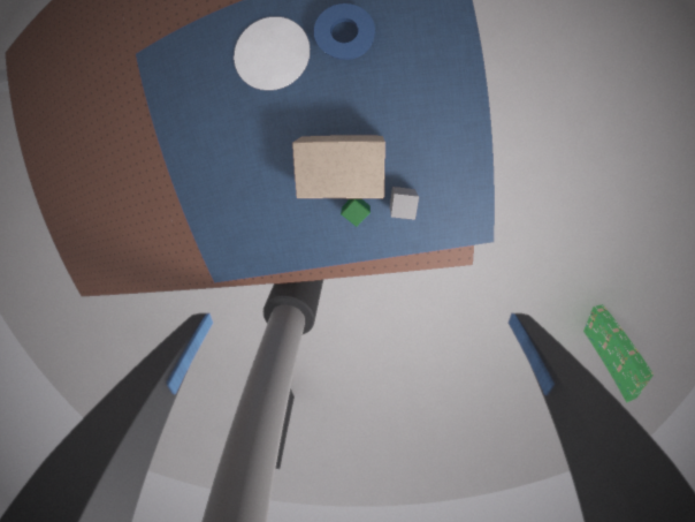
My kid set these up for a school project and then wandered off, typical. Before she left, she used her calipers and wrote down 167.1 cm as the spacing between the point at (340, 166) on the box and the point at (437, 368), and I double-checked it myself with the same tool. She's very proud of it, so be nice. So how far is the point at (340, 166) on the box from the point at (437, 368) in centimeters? 167.1 cm
